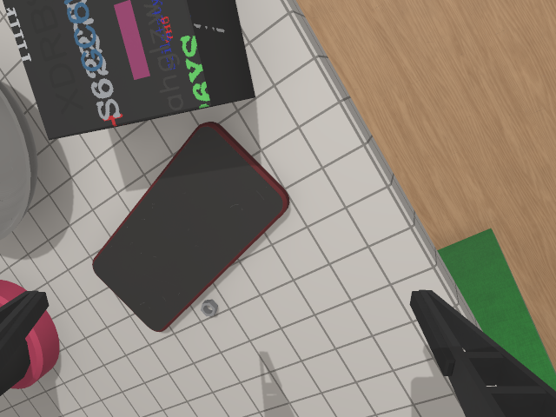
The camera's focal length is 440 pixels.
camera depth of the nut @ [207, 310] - 29.1 centimeters
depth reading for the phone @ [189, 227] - 26.9 centimeters
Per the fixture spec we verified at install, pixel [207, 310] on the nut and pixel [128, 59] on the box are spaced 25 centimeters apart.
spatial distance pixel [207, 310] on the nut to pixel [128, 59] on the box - 25 centimeters
